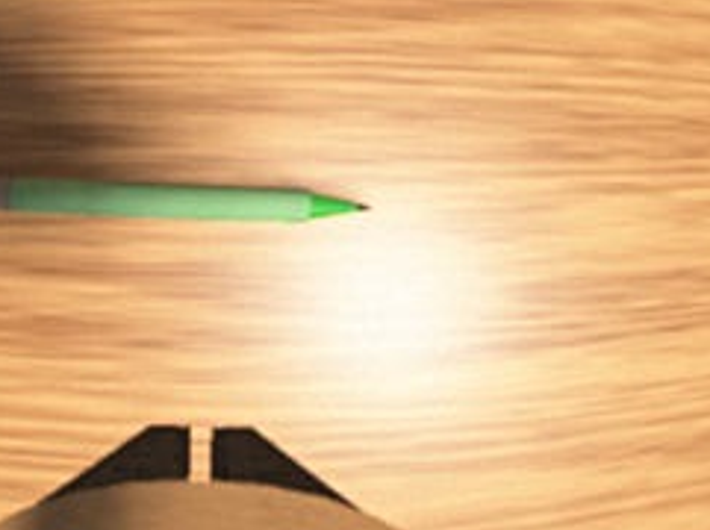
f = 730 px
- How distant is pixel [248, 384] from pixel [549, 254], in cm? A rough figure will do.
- 9 cm.
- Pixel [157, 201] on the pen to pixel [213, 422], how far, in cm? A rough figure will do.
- 7 cm.
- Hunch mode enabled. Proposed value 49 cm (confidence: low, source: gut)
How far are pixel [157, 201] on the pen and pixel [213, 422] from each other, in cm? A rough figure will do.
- 7 cm.
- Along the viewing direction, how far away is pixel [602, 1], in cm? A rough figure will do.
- 20 cm.
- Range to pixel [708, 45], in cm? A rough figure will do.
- 21 cm.
